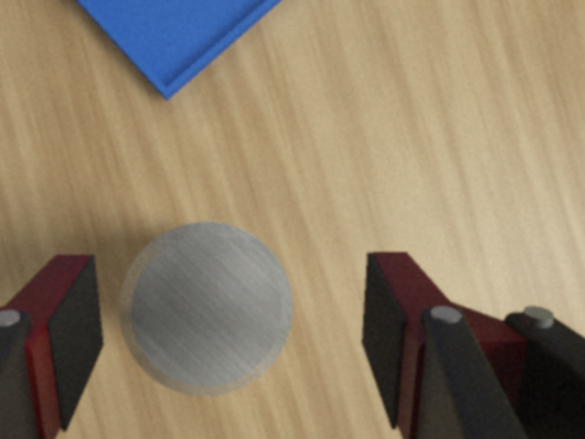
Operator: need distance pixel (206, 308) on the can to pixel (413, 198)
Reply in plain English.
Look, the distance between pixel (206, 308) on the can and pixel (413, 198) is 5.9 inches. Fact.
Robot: 5.9 inches
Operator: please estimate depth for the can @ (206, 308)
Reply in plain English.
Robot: The camera is 5.5 inches from the can @ (206, 308).
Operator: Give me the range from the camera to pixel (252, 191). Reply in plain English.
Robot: The camera is 10 inches from pixel (252, 191).
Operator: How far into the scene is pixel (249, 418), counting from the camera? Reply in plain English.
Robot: The camera is 9.9 inches from pixel (249, 418).
